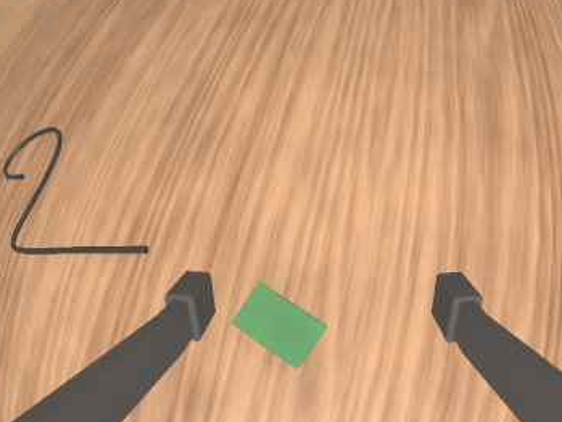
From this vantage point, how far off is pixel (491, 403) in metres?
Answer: Depth: 0.163 meters.
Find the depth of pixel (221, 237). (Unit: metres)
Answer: Close to 0.237 meters.
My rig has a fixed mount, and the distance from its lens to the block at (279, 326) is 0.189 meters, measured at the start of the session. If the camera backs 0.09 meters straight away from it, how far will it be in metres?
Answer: That would be 0.279 meters.
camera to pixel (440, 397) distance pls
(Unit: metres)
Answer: 0.173 meters.
